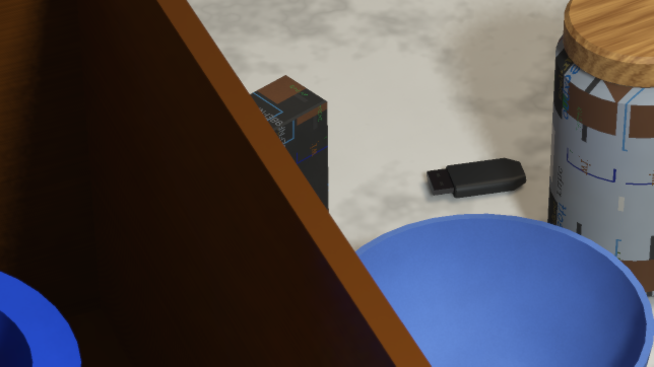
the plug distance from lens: 1.22 m
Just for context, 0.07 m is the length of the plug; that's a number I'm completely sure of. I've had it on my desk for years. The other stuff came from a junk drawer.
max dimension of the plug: 0.07 m
